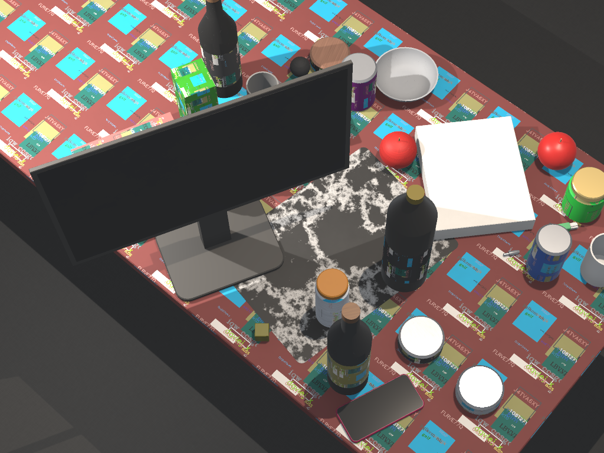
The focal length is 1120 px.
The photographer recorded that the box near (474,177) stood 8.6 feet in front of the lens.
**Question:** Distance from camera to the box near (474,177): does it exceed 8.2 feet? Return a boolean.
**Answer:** true

